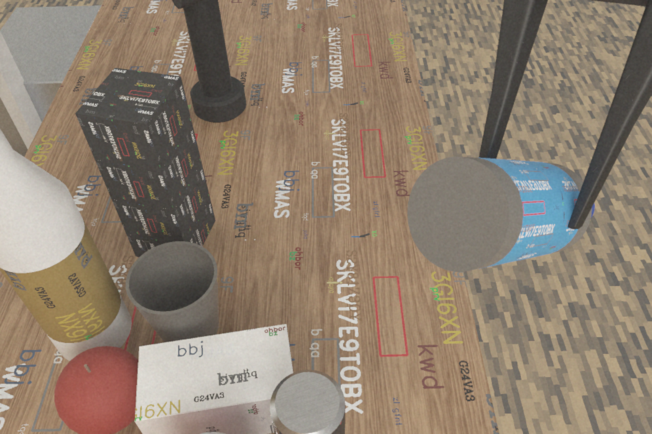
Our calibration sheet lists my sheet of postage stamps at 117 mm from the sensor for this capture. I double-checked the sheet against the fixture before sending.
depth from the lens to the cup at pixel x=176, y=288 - 594 mm
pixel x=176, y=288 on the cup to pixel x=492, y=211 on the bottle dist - 400 mm
